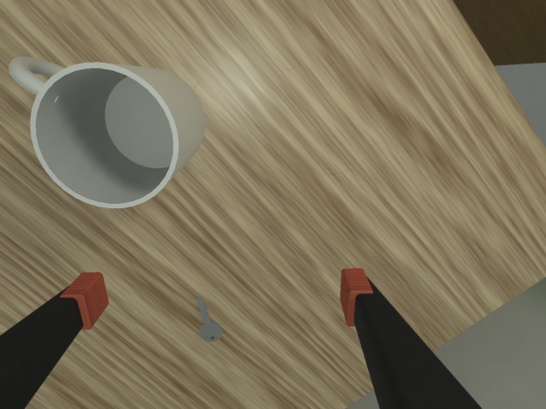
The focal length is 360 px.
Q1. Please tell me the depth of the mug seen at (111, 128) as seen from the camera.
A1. 294 mm

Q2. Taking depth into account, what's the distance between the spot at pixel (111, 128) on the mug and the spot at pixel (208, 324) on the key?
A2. 204 mm

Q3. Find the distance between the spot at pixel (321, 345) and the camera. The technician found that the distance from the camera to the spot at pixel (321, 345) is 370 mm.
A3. 370 mm

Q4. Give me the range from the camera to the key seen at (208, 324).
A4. 355 mm

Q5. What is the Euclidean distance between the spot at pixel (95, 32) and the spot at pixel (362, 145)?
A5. 225 mm

